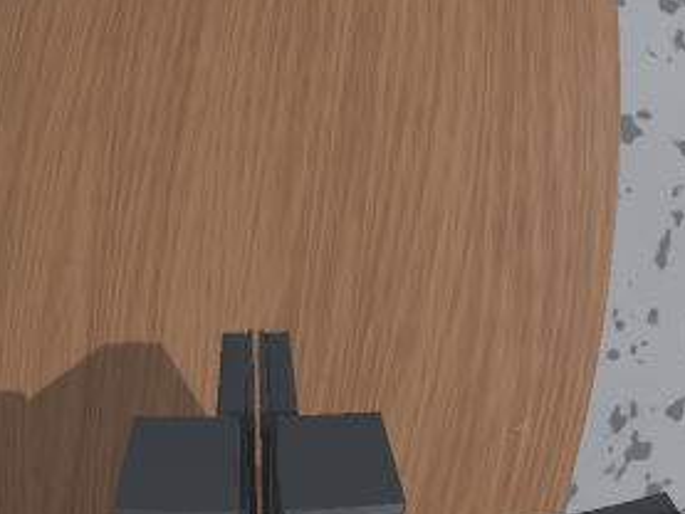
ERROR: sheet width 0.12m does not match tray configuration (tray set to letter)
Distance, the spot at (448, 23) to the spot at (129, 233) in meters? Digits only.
0.098
